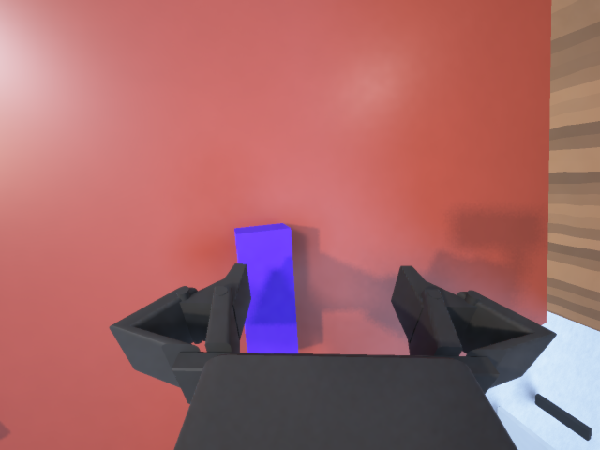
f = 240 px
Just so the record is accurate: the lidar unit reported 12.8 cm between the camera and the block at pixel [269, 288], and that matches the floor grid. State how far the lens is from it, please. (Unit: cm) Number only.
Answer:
12.8
